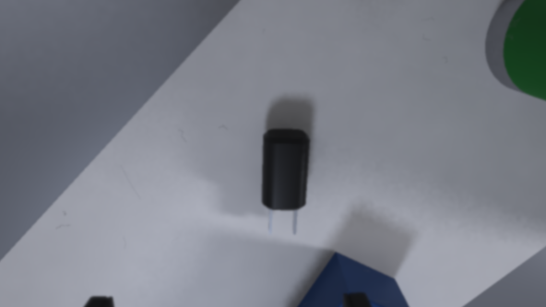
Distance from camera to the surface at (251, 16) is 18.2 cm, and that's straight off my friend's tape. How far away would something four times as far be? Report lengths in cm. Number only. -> 72.8
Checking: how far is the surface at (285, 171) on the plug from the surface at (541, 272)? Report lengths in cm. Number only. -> 17.5
